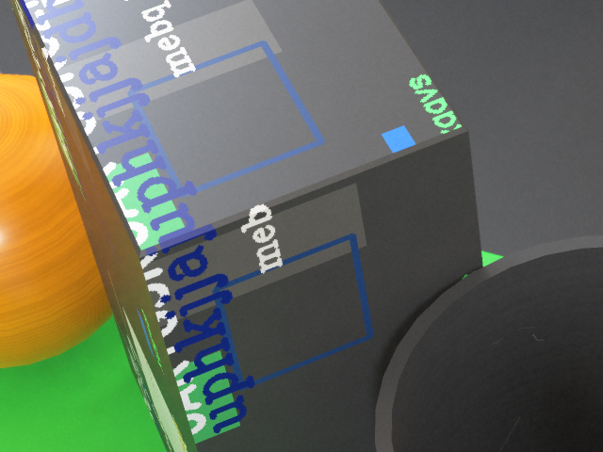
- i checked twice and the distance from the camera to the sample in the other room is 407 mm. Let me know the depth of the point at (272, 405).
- 388 mm or so.
